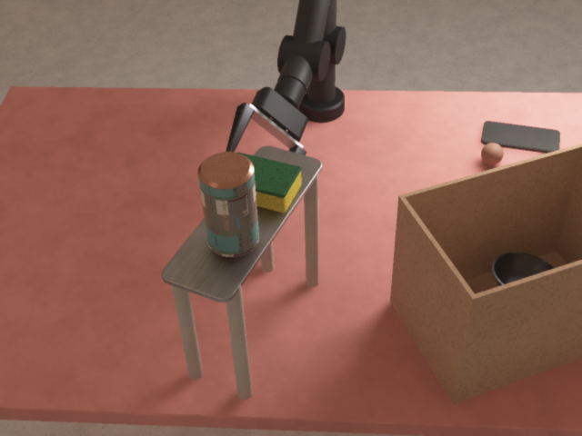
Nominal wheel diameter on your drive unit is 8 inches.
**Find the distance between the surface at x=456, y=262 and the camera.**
It's roughly 49.8 inches from the lens.

